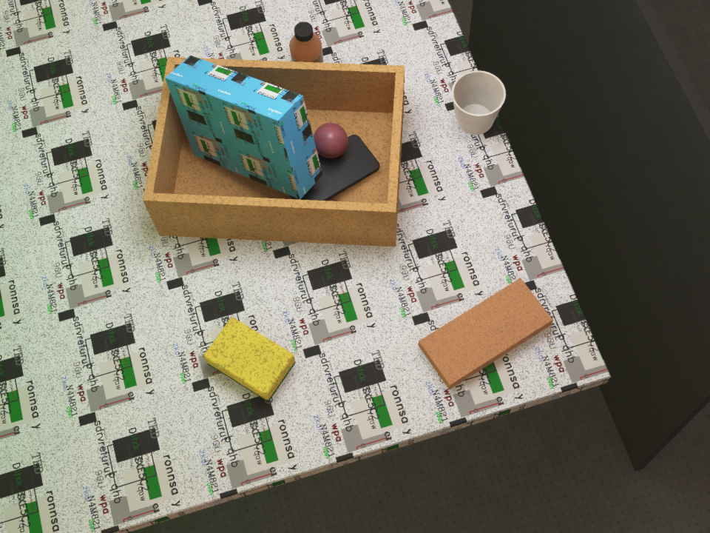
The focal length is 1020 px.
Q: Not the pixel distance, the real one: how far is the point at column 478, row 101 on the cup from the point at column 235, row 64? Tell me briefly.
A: That's roughly 0.41 m.
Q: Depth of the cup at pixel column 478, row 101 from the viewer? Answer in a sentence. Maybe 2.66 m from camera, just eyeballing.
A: The cup at pixel column 478, row 101 sits about 1.7 m away.
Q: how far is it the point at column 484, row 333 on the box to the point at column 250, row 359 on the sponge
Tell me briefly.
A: Just about 0.35 m.
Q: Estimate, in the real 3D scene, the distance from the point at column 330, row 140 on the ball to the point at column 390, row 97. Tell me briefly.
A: It's about 0.14 m.
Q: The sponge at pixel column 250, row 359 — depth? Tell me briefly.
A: About 1.5 m from the camera.
